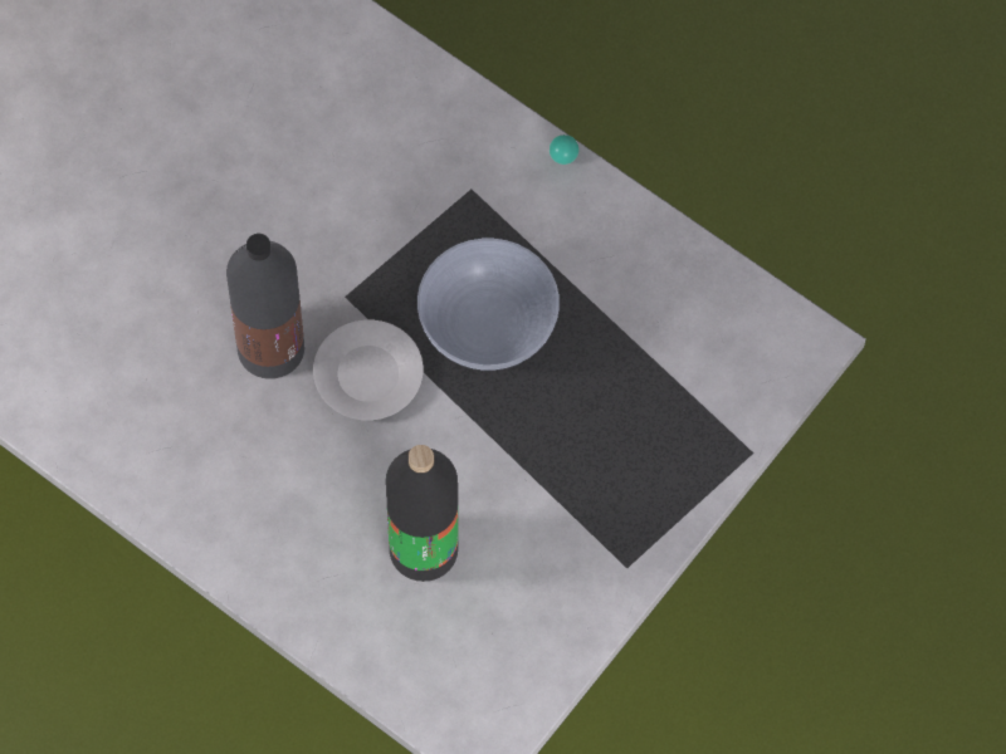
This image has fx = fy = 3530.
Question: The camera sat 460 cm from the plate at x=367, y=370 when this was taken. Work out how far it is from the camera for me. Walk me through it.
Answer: Depth: about 460.0 cm, as given
There's nothing to calculate: the depth is 460.0 cm.
